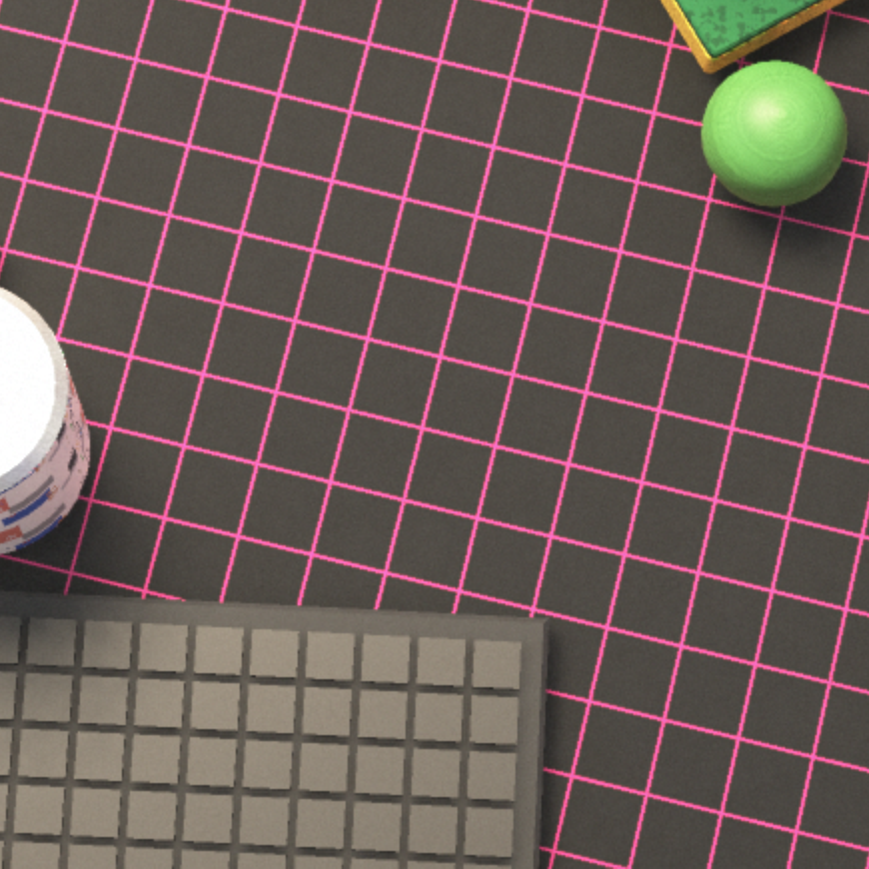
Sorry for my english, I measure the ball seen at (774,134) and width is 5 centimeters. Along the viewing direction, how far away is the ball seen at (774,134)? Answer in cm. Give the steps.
Real size ≈ 5.0 cm (as stated)
Endpoints: (724, 184), (825, 83)
Size in pixels = √((825 − 724)² + (184 − 83)²) = 143 px
Focal length ≈ 3770 px
Depth = focal length × real size / size in pixels = 3770 × 5.0 / 143 = 131.8 cm
